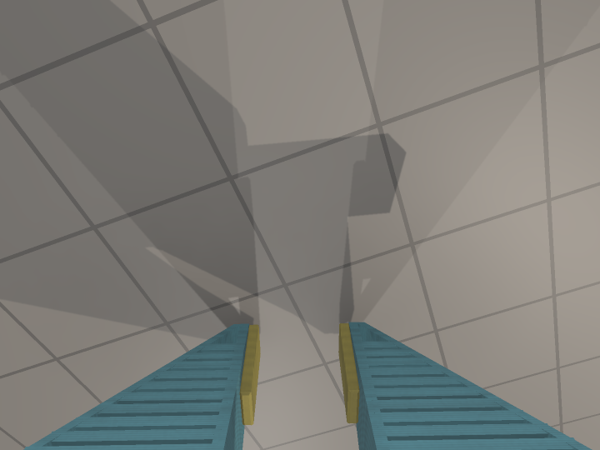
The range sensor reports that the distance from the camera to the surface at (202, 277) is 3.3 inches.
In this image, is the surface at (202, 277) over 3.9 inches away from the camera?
No
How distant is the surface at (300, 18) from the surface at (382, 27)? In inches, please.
0.4 inches
